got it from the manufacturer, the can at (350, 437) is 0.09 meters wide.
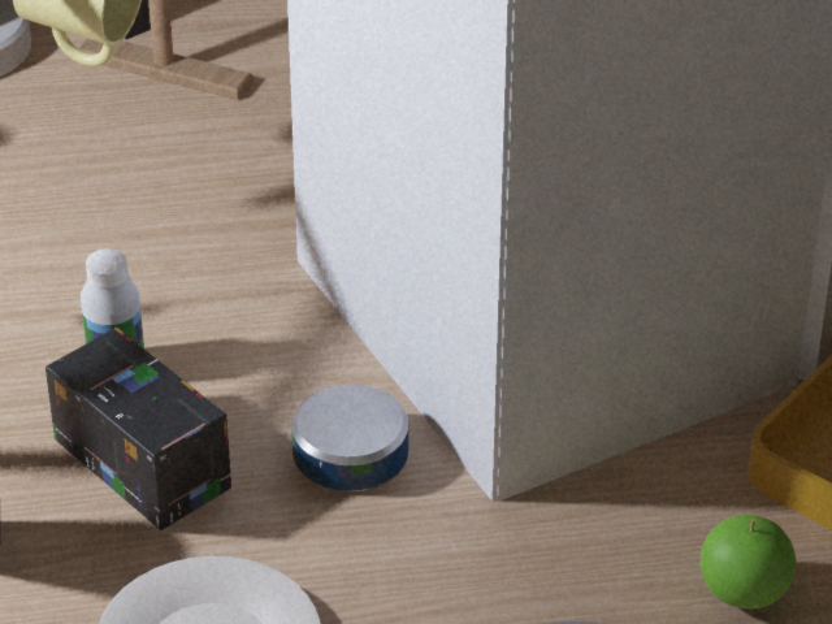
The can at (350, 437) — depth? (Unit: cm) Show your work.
Physical size = 9.0 cm (as stated)
Edge pixels: (293, 438), (407, 438)
Size in pixels = 407 - 293 = 114 px
Focal length ~ 2440 px
Depth = focal length * physical size / size in pixels = 2440 * 9.0 / 114 = 192.6 cm
